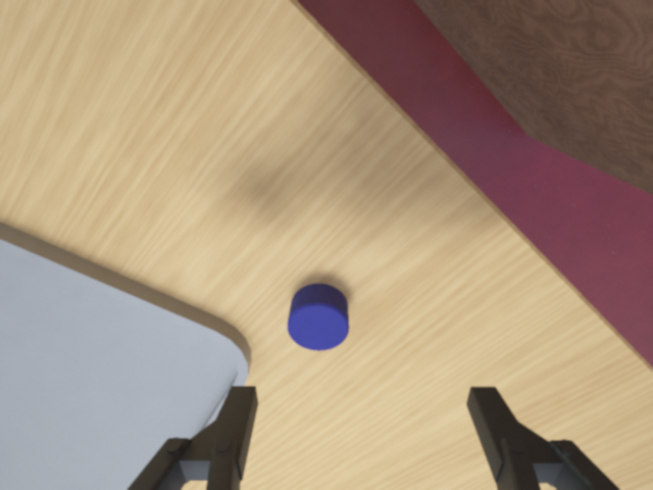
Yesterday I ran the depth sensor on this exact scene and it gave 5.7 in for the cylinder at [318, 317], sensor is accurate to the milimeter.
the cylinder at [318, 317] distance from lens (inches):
5.7
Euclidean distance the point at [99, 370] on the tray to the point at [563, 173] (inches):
34.5
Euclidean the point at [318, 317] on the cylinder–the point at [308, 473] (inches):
5.2
